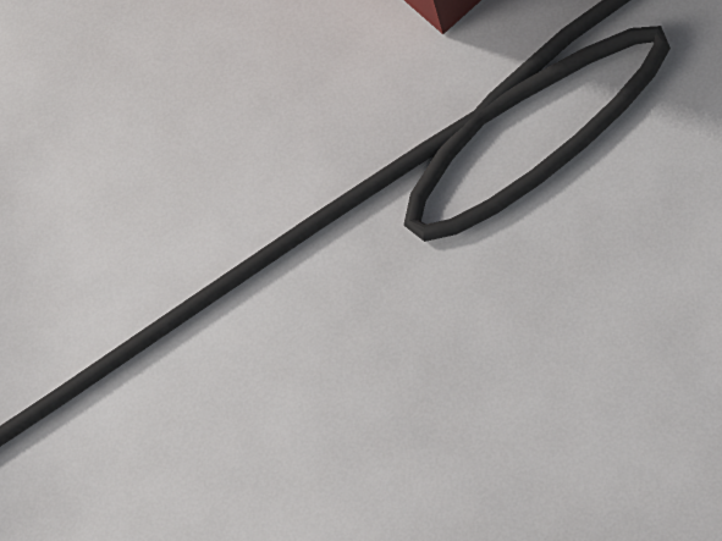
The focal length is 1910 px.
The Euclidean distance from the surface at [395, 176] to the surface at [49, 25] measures 0.112 metres.
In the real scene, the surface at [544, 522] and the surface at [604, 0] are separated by 0.139 metres, point to point.
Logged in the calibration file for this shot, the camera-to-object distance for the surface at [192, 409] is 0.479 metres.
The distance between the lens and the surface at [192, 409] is 0.479 metres.
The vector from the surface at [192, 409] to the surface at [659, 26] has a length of 0.155 metres.
